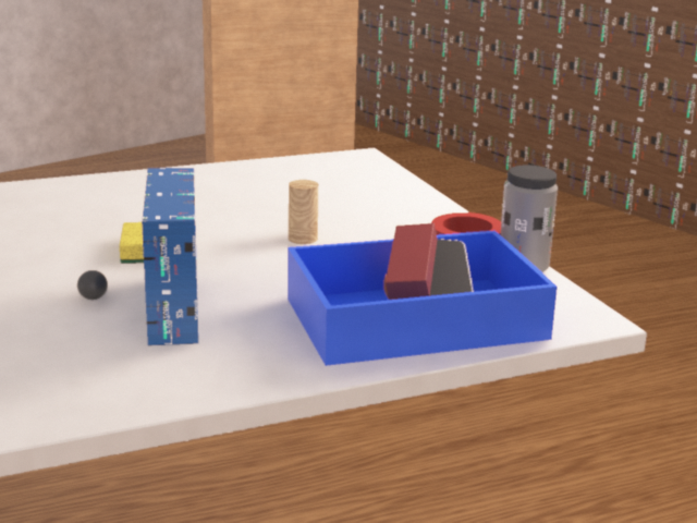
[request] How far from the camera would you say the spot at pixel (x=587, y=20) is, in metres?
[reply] roughly 4.61 m
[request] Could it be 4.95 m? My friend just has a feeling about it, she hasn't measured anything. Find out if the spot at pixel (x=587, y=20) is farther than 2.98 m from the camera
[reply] yes
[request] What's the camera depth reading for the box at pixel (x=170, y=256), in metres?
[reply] roughly 1.31 m
